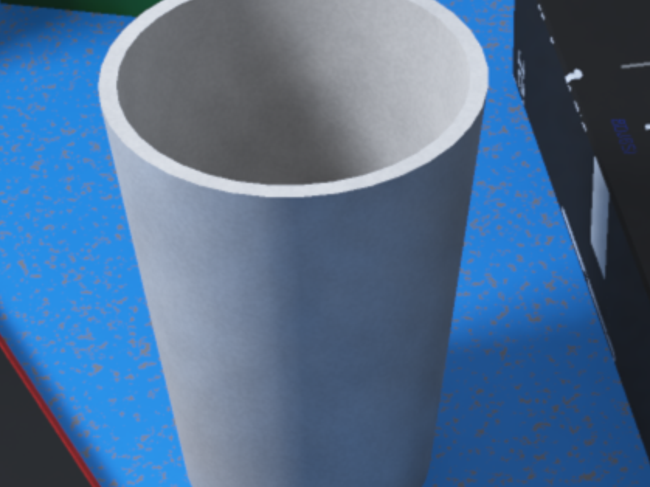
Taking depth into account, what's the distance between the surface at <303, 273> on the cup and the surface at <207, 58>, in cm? 5.7 cm
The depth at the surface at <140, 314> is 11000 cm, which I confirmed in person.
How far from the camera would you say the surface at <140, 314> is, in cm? It looks closer to 58.6 cm, so I'd double-check that 11000 cm.
